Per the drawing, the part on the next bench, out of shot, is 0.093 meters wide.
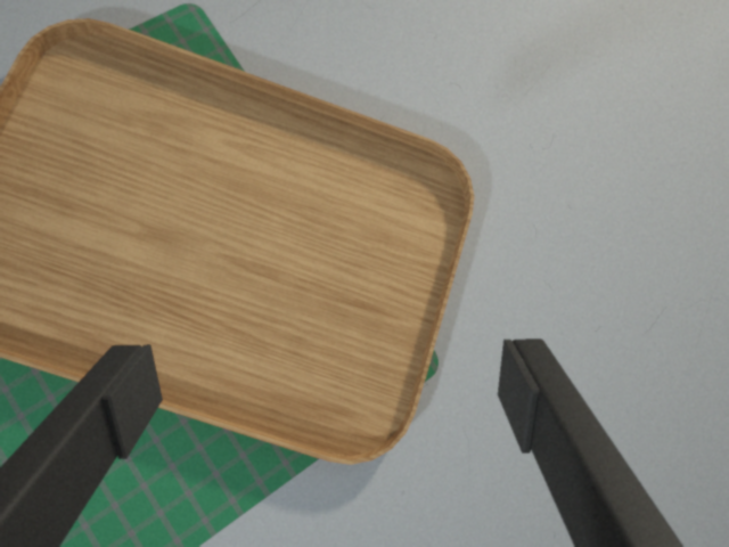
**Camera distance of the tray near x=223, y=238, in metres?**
0.272

